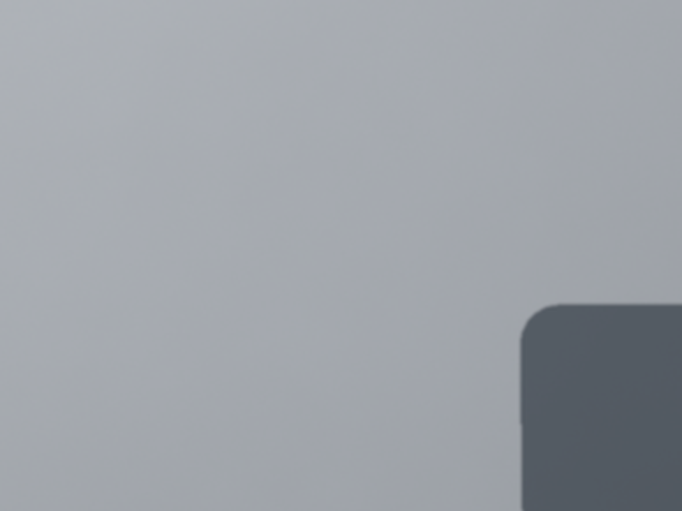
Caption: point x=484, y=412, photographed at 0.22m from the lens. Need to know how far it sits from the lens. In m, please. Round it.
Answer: 0.22m
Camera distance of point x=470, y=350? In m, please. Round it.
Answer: 0.22m
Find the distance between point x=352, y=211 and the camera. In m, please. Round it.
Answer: 0.21m
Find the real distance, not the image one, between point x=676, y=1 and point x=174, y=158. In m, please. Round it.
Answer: 0.1m
